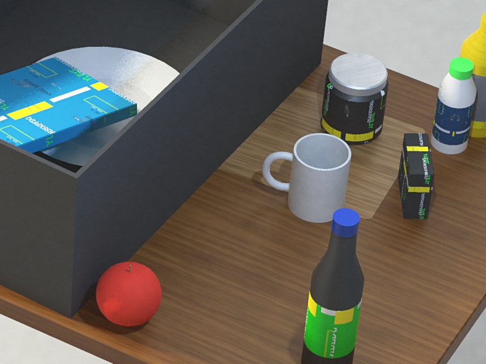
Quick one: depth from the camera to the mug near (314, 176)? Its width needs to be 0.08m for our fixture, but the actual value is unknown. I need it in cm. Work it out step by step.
True size ≈ 10.8 cm
Edges: (262, 170), (347, 181)
Size in the image = √((347 − 262)² + (181 − 170)²) = 86 px
Focal length ≈ 2620 px
Depth = focal length × true size ÷ size in the image = 2620 × 10.8 ÷ 86 = 329.0 cm
